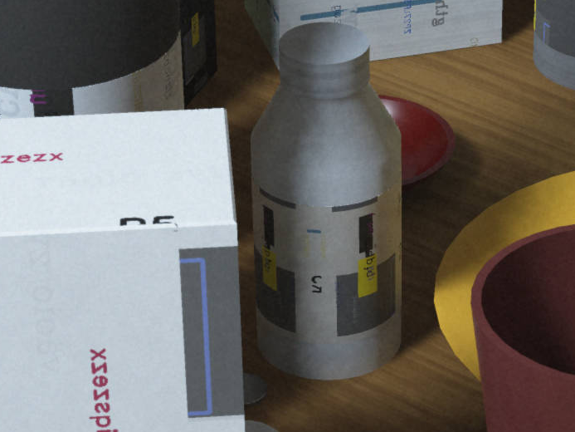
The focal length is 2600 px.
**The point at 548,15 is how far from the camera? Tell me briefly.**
Seen from the camera, the point at 548,15 lies at a depth of 106.3 cm.

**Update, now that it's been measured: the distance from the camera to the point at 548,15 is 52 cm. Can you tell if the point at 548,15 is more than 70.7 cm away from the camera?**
Nope

